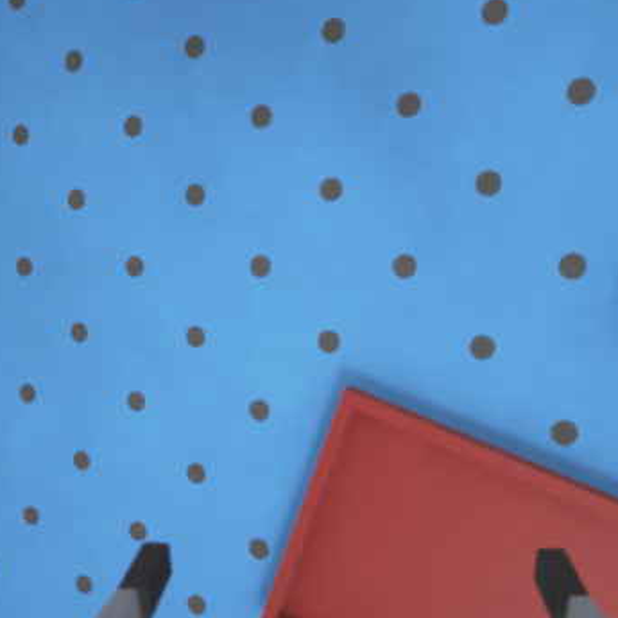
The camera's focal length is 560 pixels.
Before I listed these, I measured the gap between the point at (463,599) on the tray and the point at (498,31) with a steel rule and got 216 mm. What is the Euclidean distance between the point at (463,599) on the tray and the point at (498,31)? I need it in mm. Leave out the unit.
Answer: 216
